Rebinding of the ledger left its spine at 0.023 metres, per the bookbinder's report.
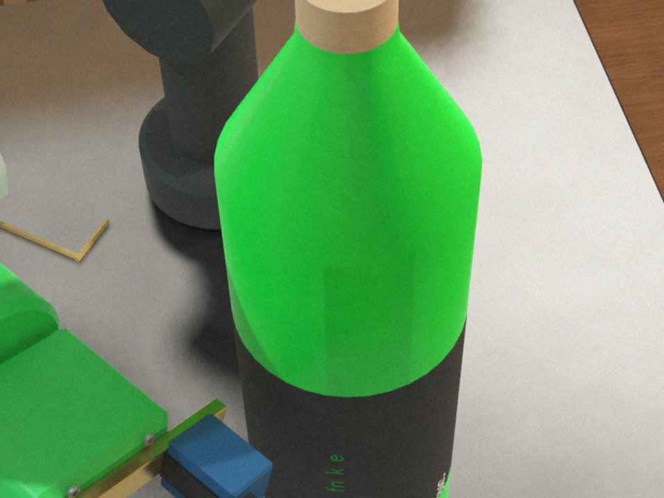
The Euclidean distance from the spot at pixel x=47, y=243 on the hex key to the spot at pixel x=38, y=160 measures 0.061 metres.
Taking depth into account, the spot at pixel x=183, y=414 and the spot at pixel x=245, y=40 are 0.181 metres apart.
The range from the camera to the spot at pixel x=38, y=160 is 0.771 metres.
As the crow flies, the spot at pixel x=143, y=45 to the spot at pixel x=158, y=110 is 0.095 metres.
